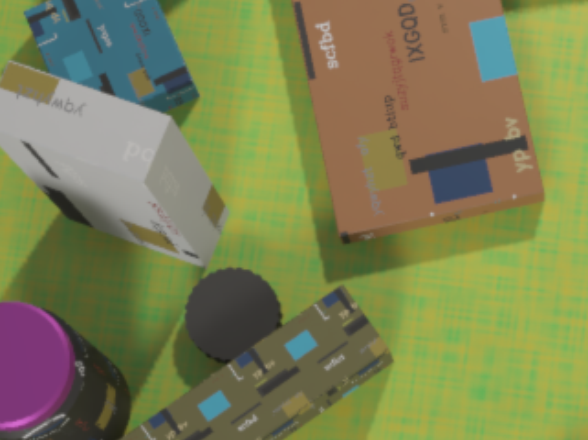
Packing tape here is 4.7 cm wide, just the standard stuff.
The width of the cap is 5.4 cm.
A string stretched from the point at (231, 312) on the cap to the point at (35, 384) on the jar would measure 15.6 cm.
